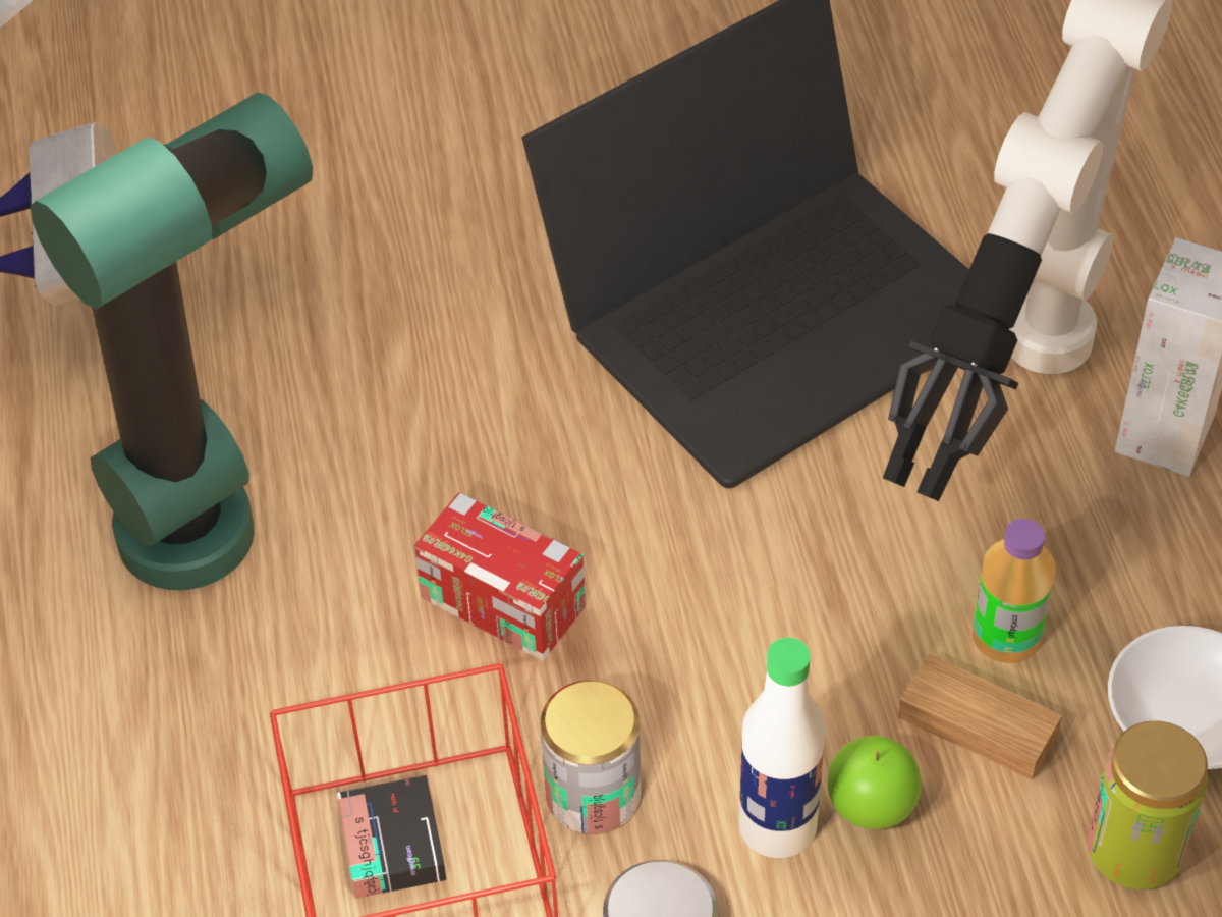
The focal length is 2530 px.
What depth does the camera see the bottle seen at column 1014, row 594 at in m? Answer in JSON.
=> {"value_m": 1.96}
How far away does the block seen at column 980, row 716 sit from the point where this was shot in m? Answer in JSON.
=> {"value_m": 1.97}
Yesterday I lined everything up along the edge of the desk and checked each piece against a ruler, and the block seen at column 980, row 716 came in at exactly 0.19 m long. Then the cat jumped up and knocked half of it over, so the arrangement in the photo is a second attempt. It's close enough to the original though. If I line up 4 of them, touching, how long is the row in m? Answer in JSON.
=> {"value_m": 0.76}
